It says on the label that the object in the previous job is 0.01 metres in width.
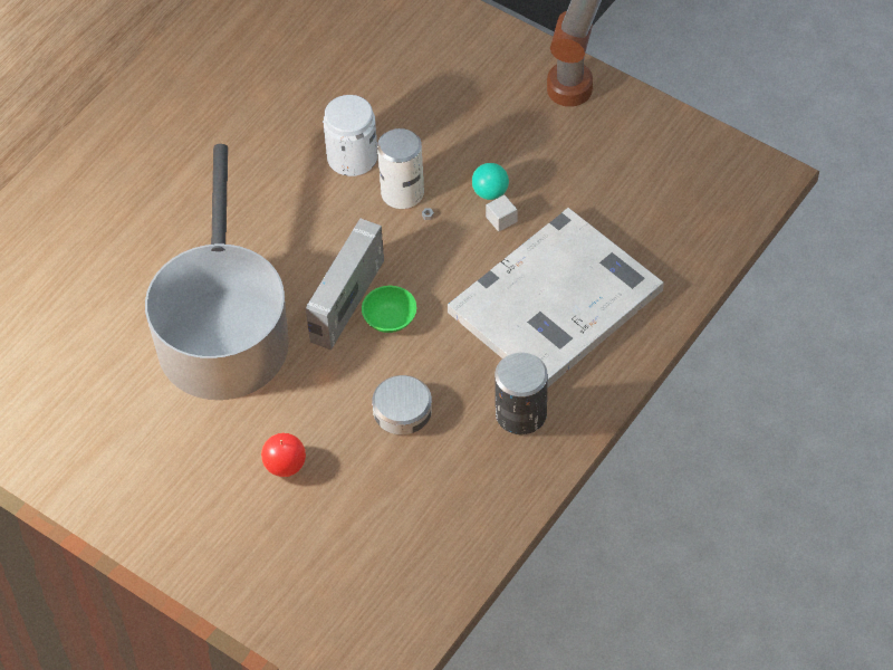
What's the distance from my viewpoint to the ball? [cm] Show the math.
Physical size ≈ 5.4 cm
Edges: (472, 181), (508, 181)
Size in the image = 508 - 472 = 36 px
Focal length ≈ 2230 px
Depth = focal length · physical size / size in the image = 2230 · 5.4 / 36 = 334.5 cm
